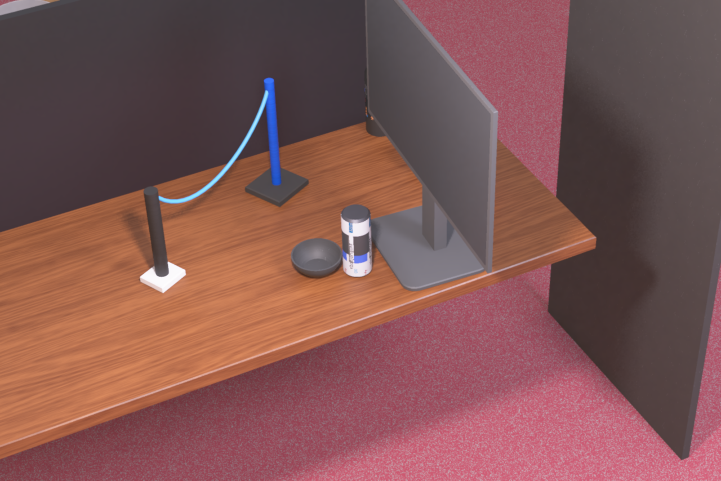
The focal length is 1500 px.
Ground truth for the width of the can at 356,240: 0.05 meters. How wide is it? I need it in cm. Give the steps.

Physical span: about 5.0 cm, as given
Answer: 5.0 cm
